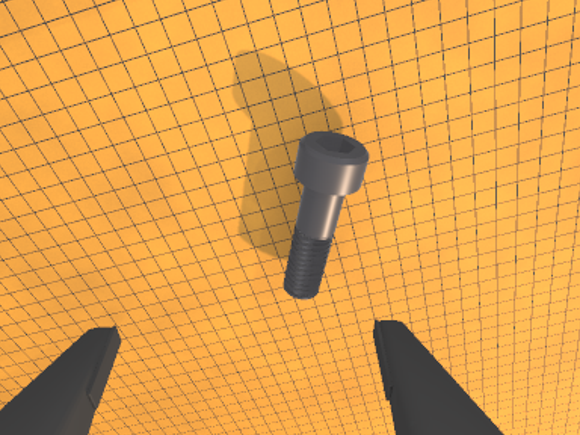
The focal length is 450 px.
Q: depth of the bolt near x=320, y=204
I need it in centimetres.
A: 19.9
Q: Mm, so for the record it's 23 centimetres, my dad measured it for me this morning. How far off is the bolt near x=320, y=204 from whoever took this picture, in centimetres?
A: 23
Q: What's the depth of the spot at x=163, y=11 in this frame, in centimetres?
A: 20.4
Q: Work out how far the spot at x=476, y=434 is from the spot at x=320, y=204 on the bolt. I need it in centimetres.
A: 14.8
